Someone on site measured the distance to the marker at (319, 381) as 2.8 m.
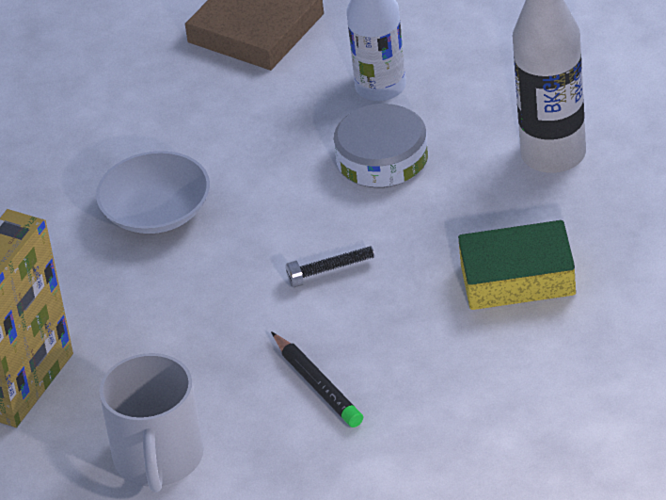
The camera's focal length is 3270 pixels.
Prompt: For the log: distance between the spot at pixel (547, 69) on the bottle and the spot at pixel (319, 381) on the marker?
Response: around 0.36 m

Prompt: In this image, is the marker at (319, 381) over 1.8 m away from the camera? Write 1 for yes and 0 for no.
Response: 1

